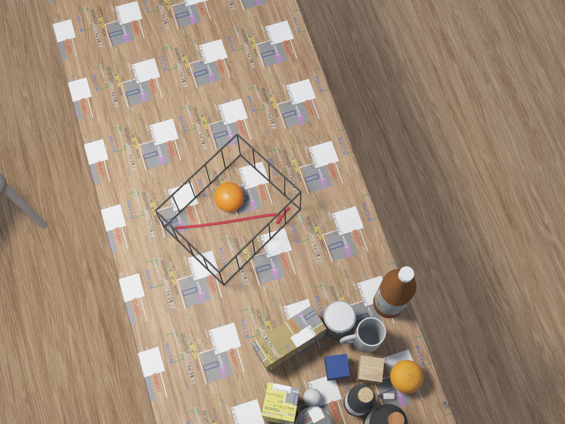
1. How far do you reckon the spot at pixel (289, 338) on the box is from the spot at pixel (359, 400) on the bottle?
About 0.8 feet.
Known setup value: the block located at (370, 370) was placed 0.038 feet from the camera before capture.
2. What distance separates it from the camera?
I think there's been a mix-up: it looks like 5.7 feet, not 0.038 feet.
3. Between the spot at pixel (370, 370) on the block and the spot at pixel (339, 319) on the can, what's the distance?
About 0.5 feet.
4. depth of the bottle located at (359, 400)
About 5.2 feet.
